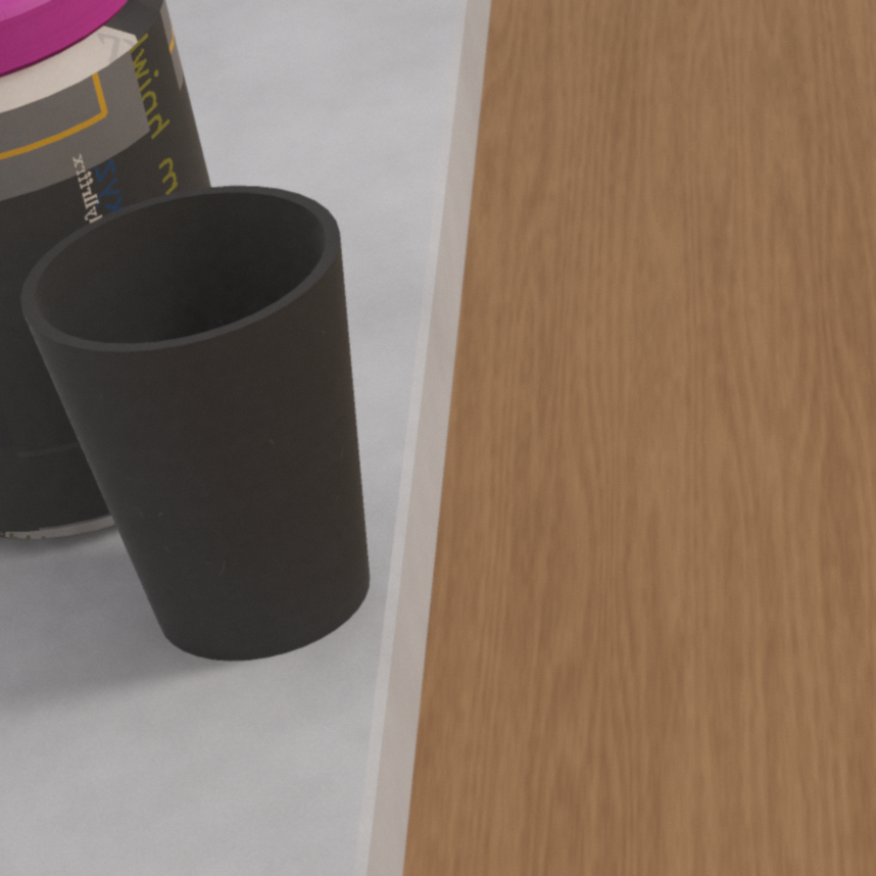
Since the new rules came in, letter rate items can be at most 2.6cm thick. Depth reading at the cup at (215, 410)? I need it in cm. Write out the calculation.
True size ≈ 9.9 cm
Edges: (150, 199), (337, 628)
Size in the image = sqrt((337 - 150)^2 + (628 - 199)^2) = 468 px
Focal length ≈ 3430 px
Distance = focal length * true size / size in the image = 3430 * 9.9 / 468 = 72.6 cm
